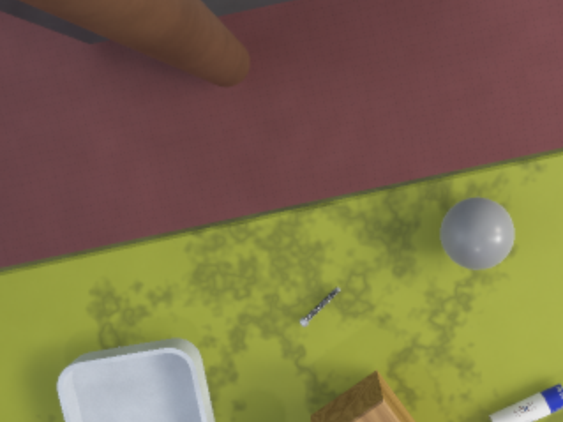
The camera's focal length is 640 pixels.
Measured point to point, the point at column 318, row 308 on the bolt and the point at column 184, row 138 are 87.7 centimetres apart.
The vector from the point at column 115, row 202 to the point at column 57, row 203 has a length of 11 centimetres.
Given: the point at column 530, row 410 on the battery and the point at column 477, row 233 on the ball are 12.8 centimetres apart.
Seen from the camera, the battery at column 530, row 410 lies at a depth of 38.8 centimetres.
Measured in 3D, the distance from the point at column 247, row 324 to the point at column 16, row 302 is 14.4 centimetres.
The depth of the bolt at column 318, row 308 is 39.8 centimetres.
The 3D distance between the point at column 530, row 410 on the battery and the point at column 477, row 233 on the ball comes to 12.8 centimetres.
